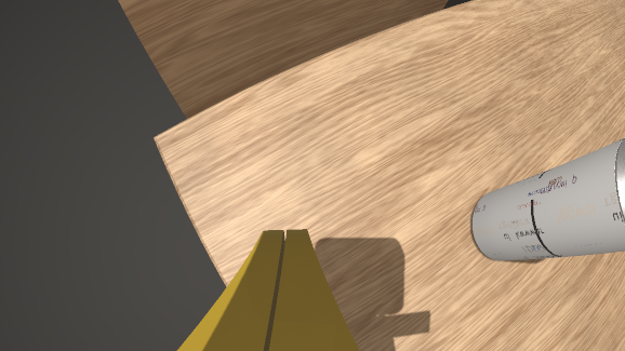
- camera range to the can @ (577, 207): 12 cm.
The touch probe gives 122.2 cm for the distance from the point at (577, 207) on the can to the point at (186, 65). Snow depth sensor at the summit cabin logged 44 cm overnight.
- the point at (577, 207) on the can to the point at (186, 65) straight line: 122.2 cm.
